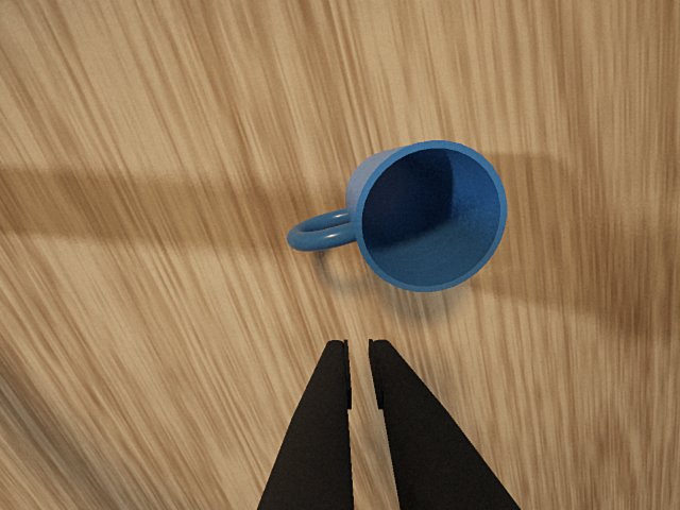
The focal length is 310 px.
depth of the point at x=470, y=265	14 cm
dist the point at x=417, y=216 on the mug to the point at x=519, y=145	8 cm
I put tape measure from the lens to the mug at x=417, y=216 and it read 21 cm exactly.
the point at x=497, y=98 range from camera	19 cm
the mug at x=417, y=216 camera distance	21 cm
